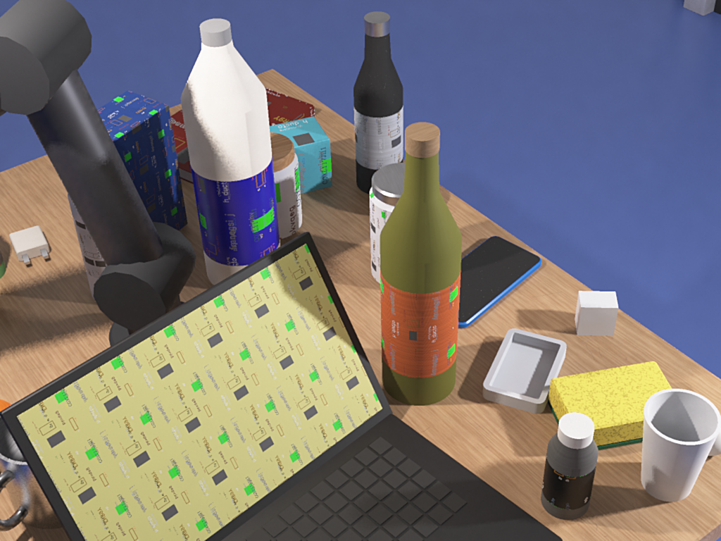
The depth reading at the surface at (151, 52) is 140.2in.
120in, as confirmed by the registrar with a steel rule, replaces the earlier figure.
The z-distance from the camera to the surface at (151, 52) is 120in.
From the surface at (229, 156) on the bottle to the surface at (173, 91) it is 79.2in.
